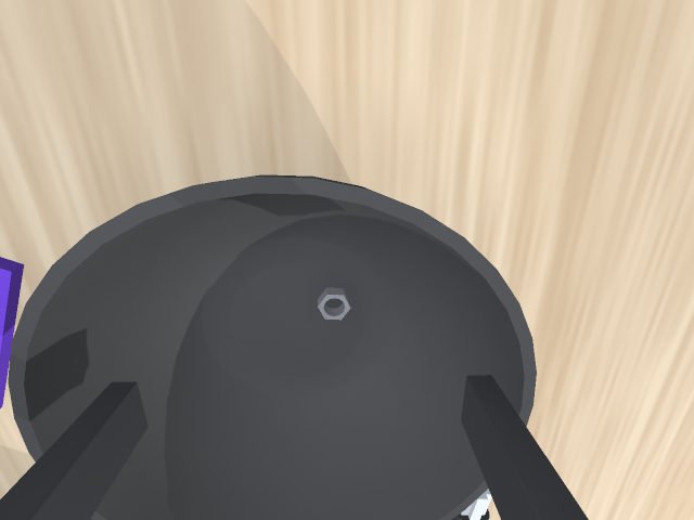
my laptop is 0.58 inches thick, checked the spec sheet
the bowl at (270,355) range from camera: 5 inches
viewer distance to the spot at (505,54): 4 inches
